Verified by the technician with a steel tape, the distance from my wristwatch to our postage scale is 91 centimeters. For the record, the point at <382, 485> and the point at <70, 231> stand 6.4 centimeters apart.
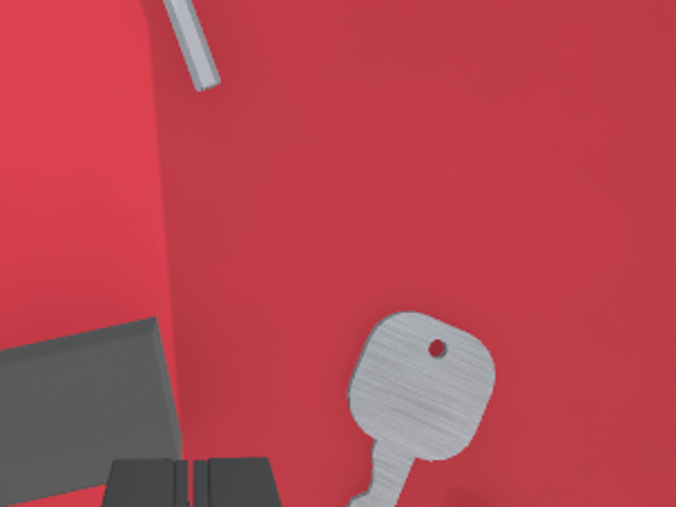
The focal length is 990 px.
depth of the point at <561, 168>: 16.8 centimeters.
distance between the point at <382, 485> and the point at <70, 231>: 6.4 centimeters.
